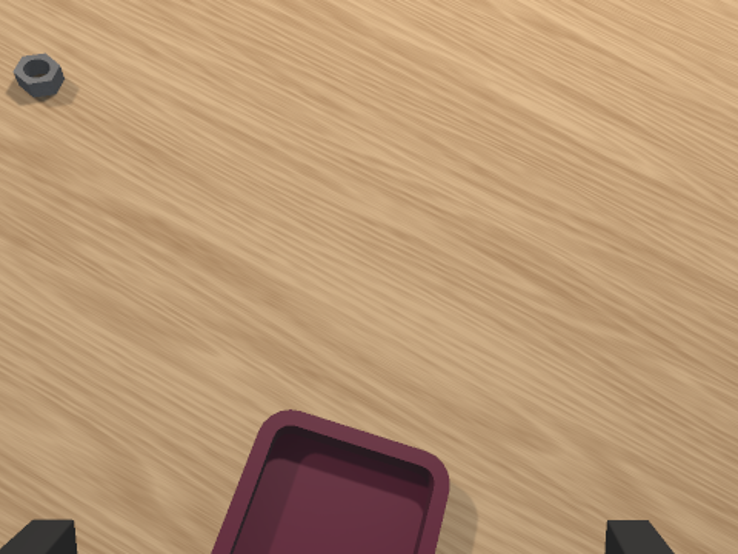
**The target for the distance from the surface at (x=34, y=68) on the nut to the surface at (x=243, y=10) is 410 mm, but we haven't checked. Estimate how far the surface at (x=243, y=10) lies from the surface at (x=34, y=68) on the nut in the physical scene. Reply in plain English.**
About 100 mm apart.

